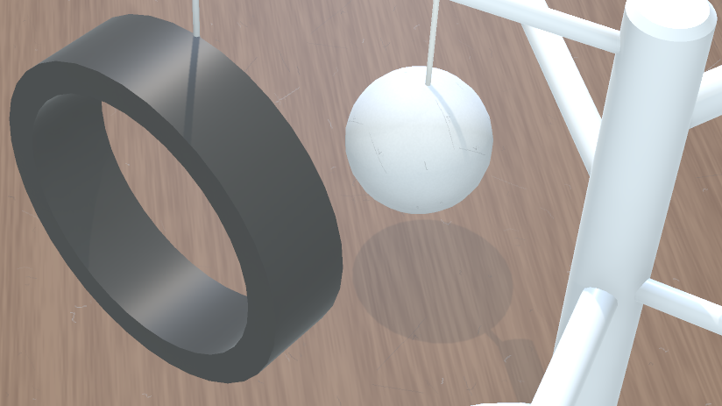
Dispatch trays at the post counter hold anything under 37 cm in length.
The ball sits 57 cm from the camera.
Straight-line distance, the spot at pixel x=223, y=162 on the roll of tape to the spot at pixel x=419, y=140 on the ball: 23 cm.
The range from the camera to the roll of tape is 35 cm.
